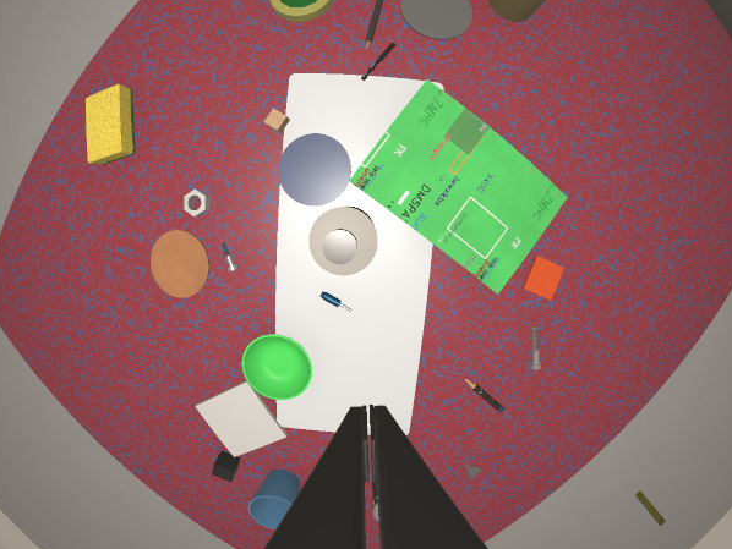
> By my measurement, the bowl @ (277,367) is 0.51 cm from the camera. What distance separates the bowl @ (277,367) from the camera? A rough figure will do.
Roughly 0.51m. The 0.51 cm figure must have the wrong number or unit.
